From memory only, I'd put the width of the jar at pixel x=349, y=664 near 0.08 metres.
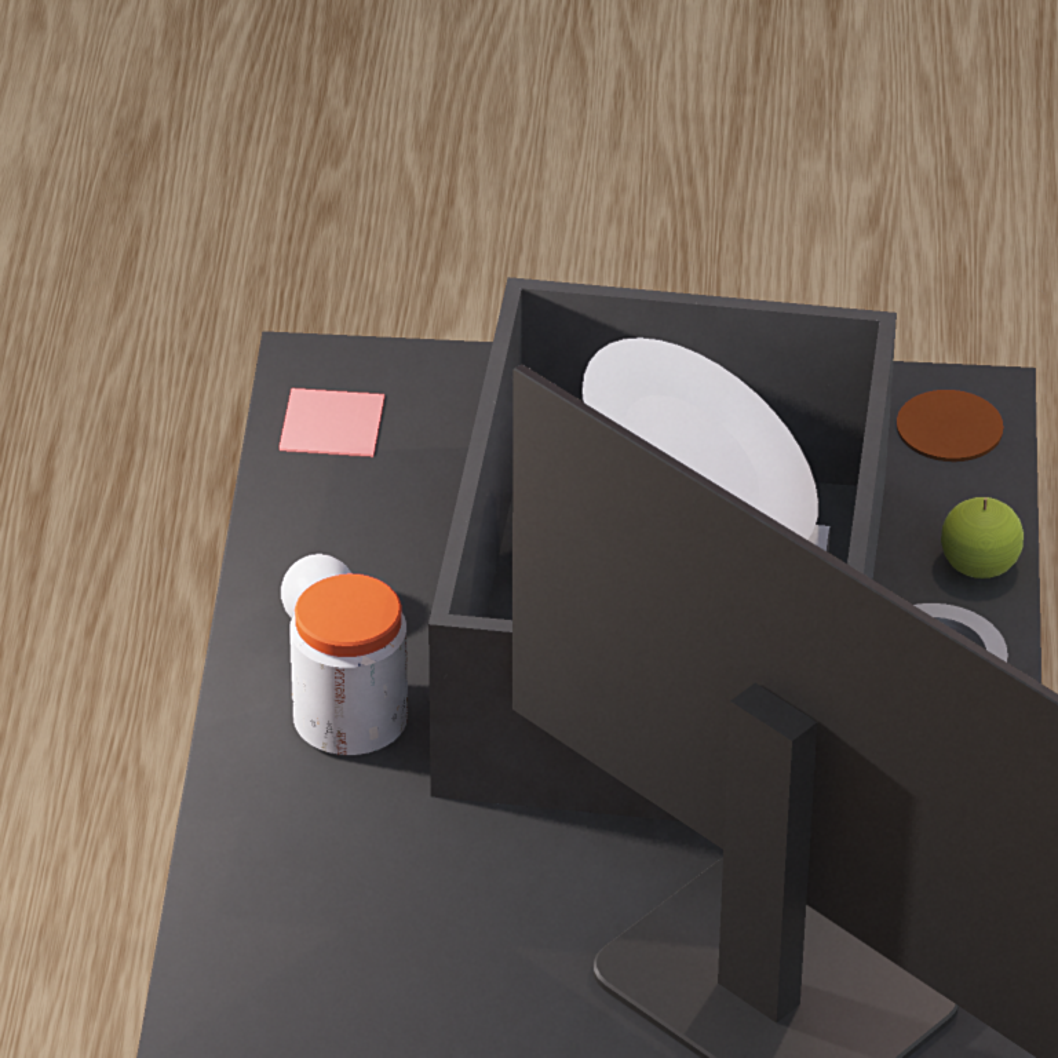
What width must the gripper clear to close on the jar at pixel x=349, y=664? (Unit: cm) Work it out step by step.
Depth ≈ 350.7 cm
Endpoints: (292, 664), (407, 664)
Span in pixels = 407 - 292 = 115 px
Focal length ≈ 4830 px
Physical span = depth × span in pixels / focal length = 350.7 × 115 / 4830 = 8.3 cm
